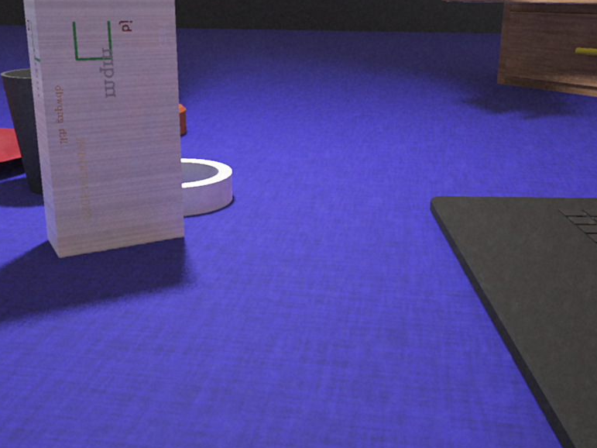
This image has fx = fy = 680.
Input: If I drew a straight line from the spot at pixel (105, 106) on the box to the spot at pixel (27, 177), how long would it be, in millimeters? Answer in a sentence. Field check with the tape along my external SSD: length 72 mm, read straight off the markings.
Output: I'd say 201 mm.
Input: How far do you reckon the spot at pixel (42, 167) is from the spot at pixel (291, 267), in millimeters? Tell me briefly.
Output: Roughly 187 mm in a straight line.
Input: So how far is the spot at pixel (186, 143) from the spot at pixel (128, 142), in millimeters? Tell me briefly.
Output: approx 353 mm
